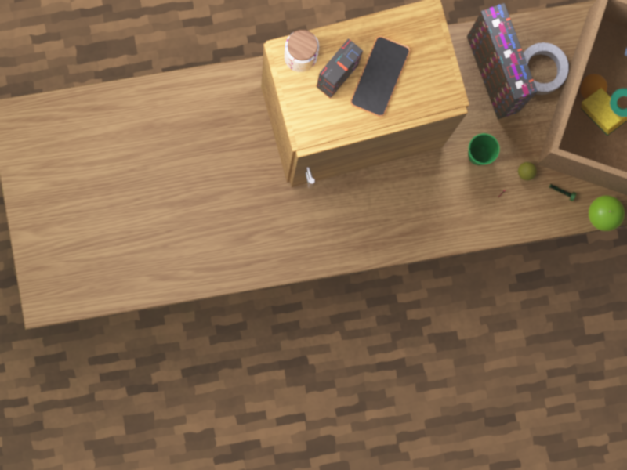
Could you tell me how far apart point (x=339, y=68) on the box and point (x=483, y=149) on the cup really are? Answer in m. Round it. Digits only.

0.8

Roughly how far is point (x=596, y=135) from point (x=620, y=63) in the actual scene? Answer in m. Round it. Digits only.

0.2

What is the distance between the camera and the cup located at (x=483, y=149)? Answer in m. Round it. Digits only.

4.9

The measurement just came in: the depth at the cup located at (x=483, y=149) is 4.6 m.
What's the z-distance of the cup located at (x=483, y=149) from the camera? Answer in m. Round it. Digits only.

4.6

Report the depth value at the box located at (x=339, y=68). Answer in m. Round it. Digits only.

3.9

